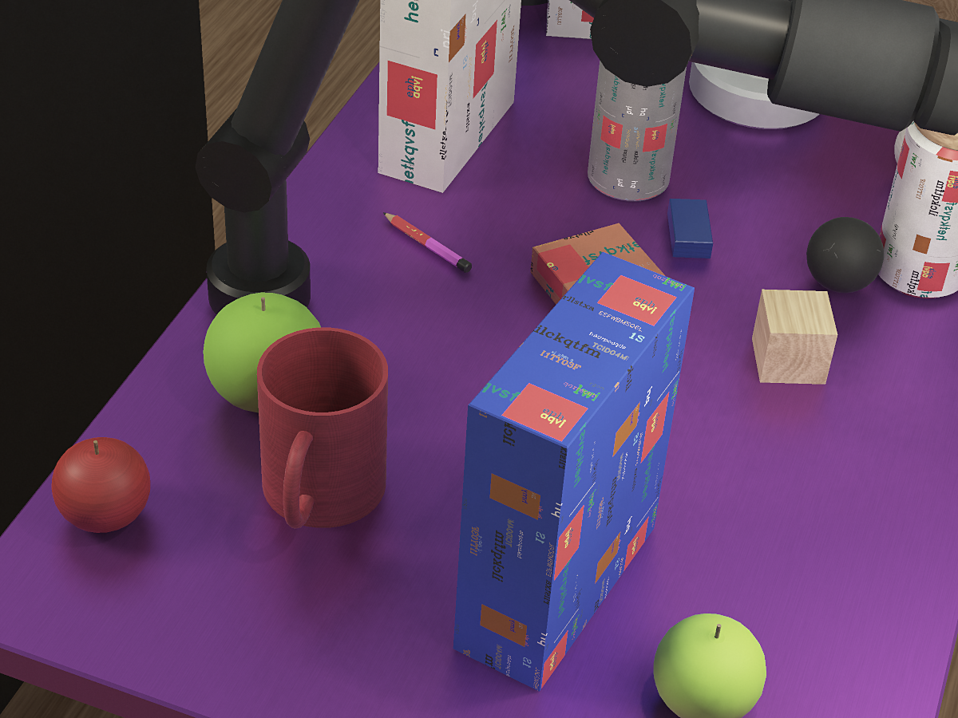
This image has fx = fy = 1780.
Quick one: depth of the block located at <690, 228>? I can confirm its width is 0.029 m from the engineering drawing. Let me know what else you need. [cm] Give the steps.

Actual span ≈ 2.9 cm (given)
Opposite edges: (669, 228), (710, 228)
Span in the image = 710 - 669 = 41 px
Depth = focal length * actual span / span in the image = 1780 * 2.9 / 41 = 125.9 cm
